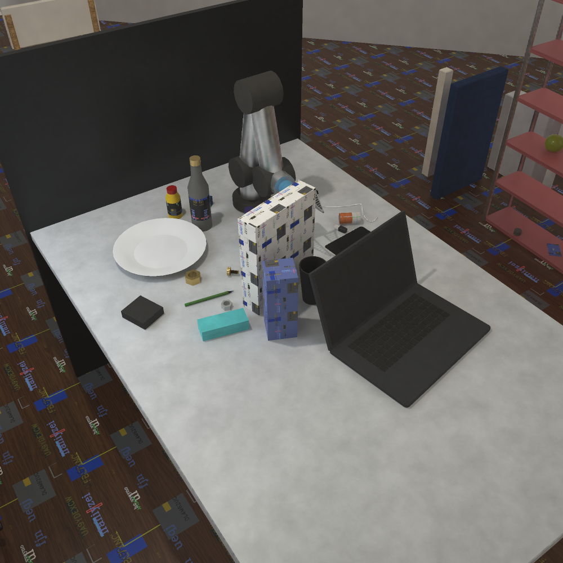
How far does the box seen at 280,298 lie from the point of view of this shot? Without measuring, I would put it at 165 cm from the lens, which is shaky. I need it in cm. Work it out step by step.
Actual span ≈ 7.9 cm
Endpoints: (263, 299), (297, 298)
Span in pixels = √((297 - 263)² + (299 - 298)²) = 34 px
Focal length ≈ 620 px
Distance from the camera = focal length × actual span / span in pixels = 620 × 7.9 / 34 = 144.1 cm
